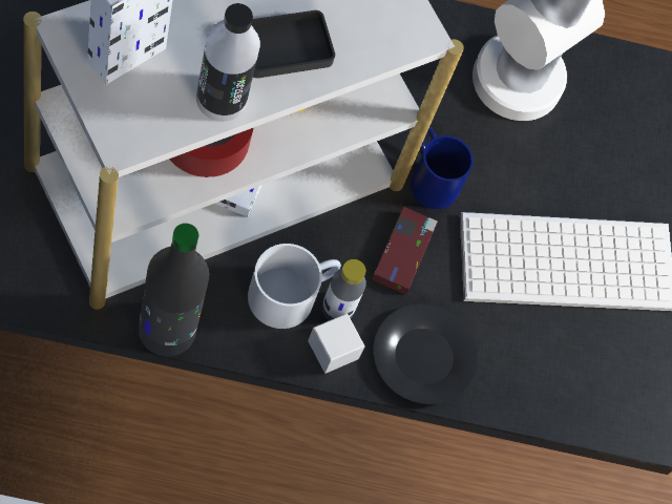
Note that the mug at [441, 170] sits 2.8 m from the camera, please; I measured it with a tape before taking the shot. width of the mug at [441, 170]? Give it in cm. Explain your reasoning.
Depth: about 280.0 cm (your figure)
Endpoints: (419, 162), (464, 182)
Span in the image = sqrt((464 - 419)^2 + (182 - 162)^2) = 49 px
Focal length: about 1740 px
Actual span = depth * span in the image / focal length = 280.0 * 49 / 1740 = 7.9 cm
